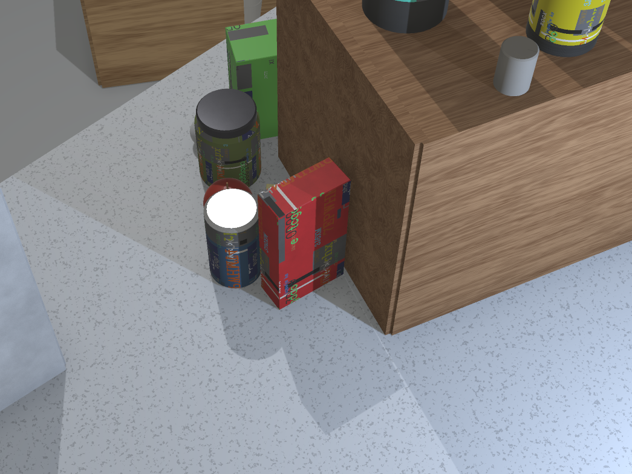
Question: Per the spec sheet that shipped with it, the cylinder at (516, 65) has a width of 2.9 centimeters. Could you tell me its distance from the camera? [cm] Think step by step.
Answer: Actual span = 2.9 cm (as stated)
Edge pixels: (497, 61), (533, 70)
Apparent span = sqrt((533 - 497)^2 + (70 - 61)^2) = 37 px
Focal length: about 960 px
Depth = focal length * actual span / apparent span = 960 * 2.9 / 37 = 75.2 cm
